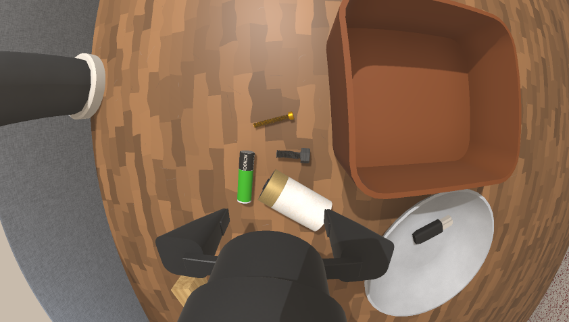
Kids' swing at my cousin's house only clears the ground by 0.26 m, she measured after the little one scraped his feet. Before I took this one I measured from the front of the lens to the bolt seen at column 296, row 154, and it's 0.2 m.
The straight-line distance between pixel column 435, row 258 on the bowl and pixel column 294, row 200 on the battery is 0.2 m.
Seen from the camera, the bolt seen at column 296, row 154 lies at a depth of 0.2 m.
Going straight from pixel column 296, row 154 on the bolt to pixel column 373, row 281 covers 0.16 m.
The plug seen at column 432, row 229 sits 0.2 m from the camera.
